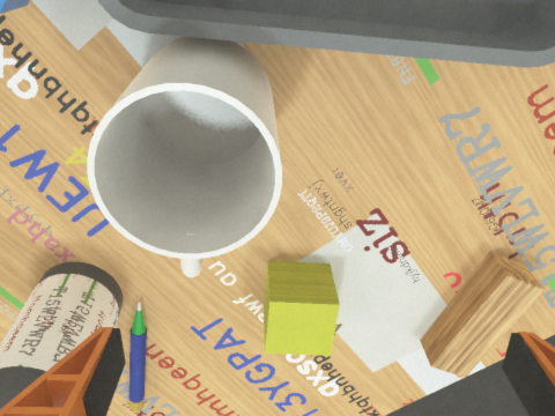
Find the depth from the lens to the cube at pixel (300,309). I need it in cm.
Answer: 33.5 cm
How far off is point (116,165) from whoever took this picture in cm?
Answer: 24.5 cm
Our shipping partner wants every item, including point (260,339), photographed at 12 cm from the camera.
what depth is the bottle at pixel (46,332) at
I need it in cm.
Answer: 30.1 cm
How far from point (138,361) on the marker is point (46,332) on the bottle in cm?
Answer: 11.4 cm
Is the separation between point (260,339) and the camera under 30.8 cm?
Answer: no
